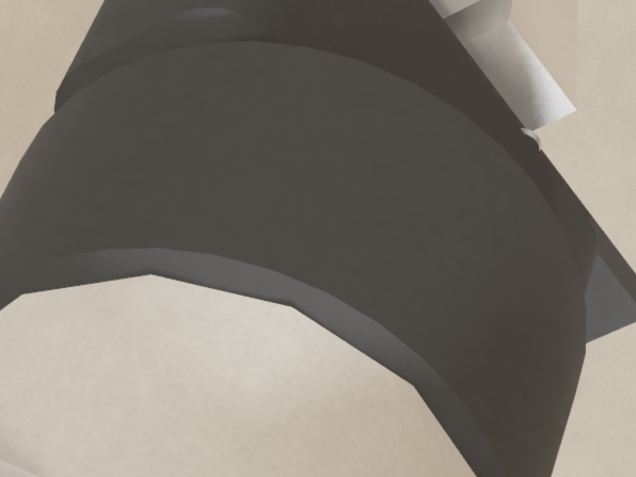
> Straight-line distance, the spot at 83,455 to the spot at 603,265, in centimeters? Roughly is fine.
Looks like 14 centimeters.
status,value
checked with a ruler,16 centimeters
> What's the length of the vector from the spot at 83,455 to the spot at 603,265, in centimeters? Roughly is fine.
Straight line: 16 centimeters.
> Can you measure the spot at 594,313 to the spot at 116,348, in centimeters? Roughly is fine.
15 centimeters
